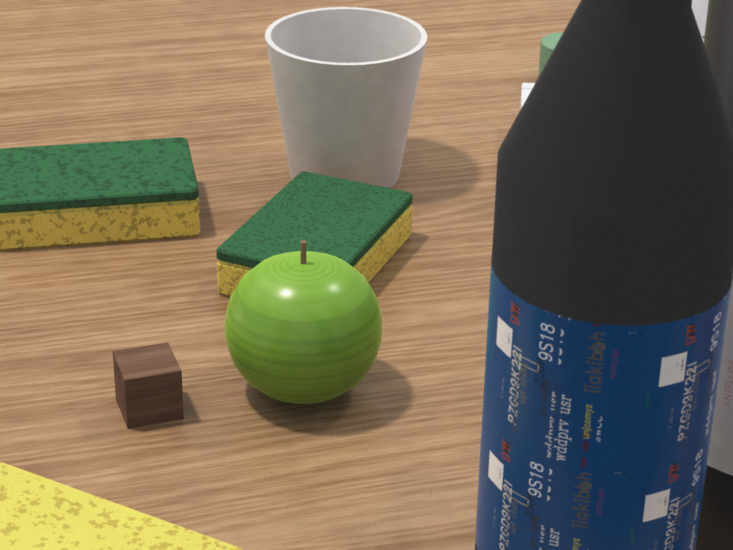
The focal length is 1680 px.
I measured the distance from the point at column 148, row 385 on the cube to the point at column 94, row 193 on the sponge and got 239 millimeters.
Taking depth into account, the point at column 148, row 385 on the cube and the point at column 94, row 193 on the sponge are 239 millimeters apart.
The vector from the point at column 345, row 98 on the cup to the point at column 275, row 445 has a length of 326 millimeters.
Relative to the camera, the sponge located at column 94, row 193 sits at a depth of 1174 millimeters.
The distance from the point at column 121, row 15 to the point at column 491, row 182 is 485 millimeters.
